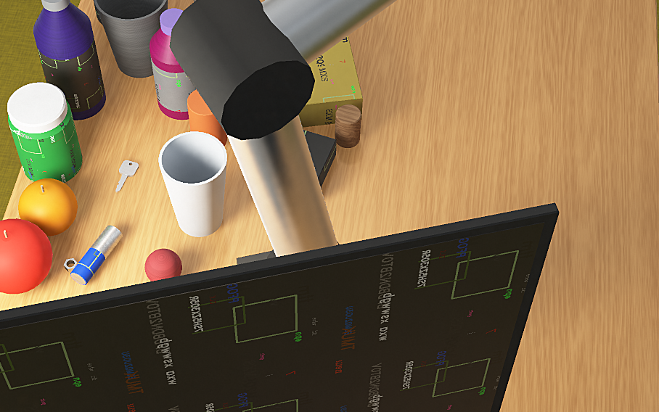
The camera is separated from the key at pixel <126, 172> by 138.1 cm.
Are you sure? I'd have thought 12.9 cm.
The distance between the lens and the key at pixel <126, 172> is 138.1 cm.
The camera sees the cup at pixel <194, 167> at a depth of 131.8 cm.
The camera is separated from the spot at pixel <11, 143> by 238.1 cm.
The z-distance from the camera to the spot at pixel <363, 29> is 152.2 cm.
